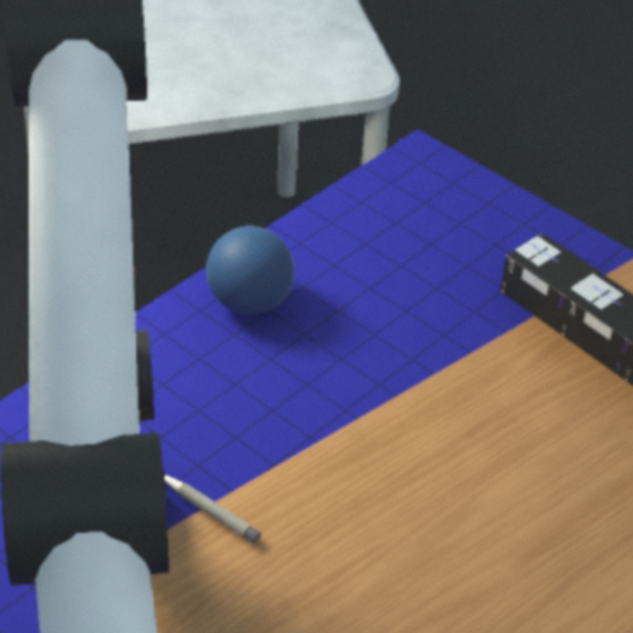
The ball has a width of 6.4 centimeters.
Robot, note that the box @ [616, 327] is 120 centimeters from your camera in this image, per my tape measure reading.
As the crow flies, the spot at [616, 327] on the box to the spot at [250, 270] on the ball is 27.8 centimeters.
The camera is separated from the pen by 110.1 centimeters.
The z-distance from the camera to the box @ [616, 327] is 120 centimeters.
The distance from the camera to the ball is 120.3 centimeters.
